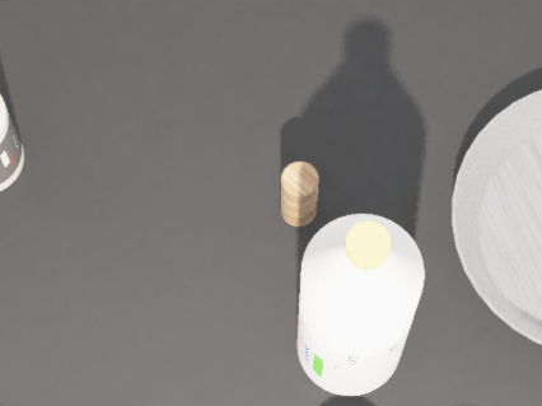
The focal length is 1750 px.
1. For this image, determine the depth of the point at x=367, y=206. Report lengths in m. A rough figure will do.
Roughly 1.5 m from the viewpoint.
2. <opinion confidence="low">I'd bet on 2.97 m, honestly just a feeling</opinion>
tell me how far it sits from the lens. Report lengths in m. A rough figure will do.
The camera is 1.5 m from the point at x=367, y=206.
